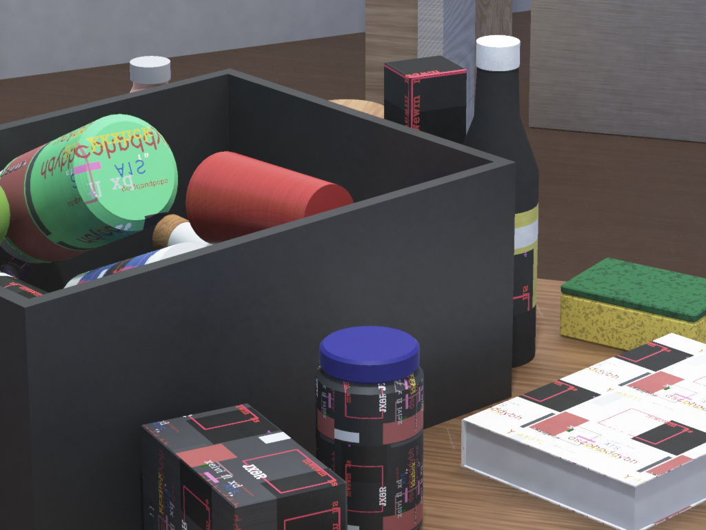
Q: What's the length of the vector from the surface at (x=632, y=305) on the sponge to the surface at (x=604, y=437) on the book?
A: 23 centimetres.
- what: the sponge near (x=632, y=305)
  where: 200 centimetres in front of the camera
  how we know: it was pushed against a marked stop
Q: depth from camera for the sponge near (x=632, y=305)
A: 200 centimetres.
